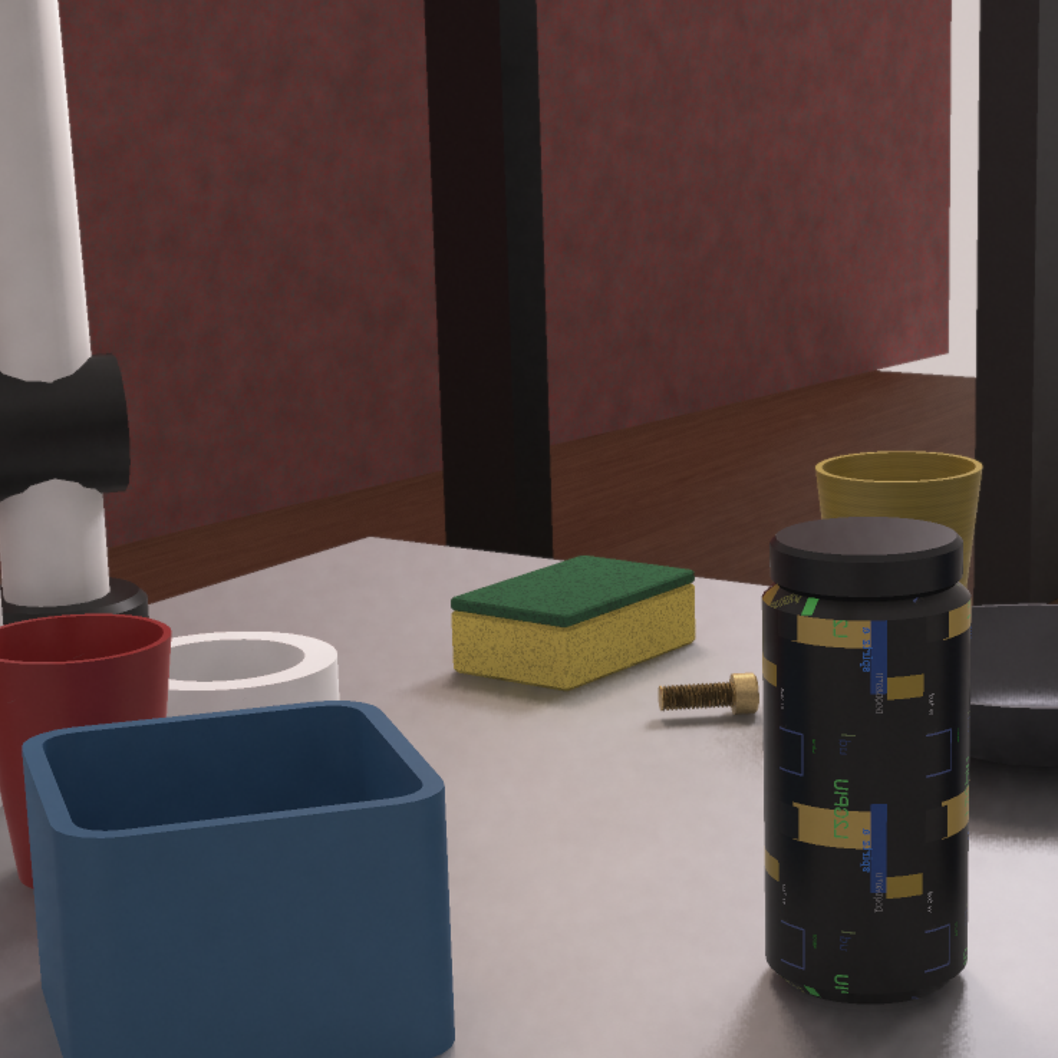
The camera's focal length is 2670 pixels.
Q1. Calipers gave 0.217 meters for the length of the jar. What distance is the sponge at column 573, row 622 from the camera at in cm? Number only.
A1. 171.1

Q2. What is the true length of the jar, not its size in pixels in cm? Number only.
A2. 21.7

